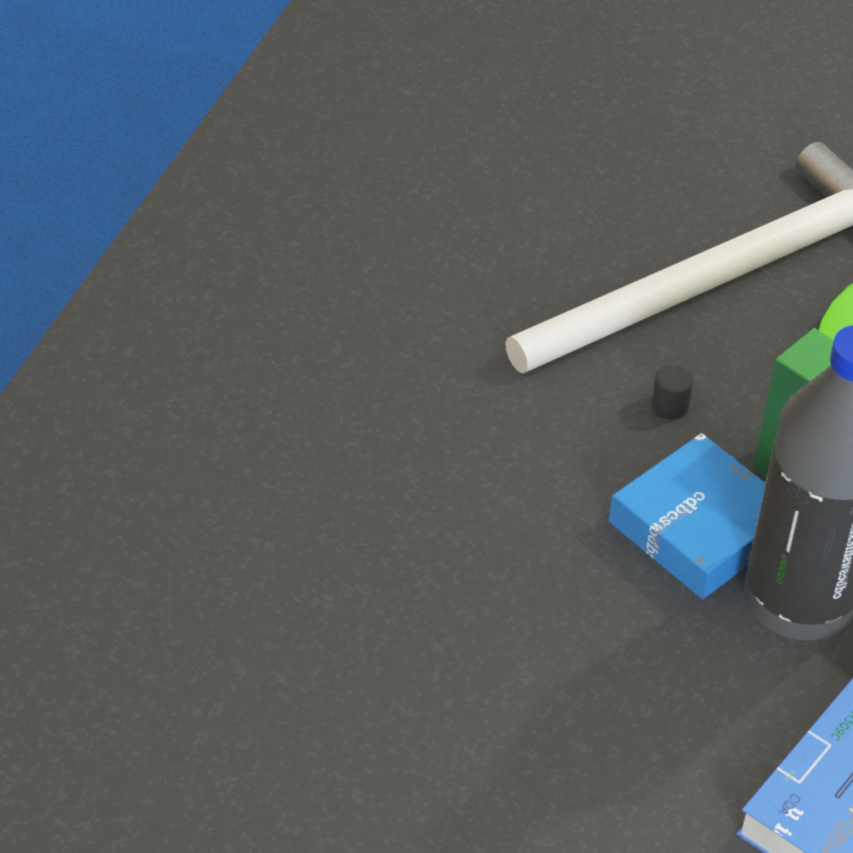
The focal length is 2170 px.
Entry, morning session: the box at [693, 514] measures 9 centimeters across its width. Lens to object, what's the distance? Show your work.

True size ≈ 9.0 cm (given)
Endpoints: (648, 470), (749, 554)
Size in the image = sqrt((749 - 648)^2 + (554 - 470)^2) = 131 px
Distance = focal length * true size / size in the image = 2170 * 9.0 / 131 = 149.1 cm
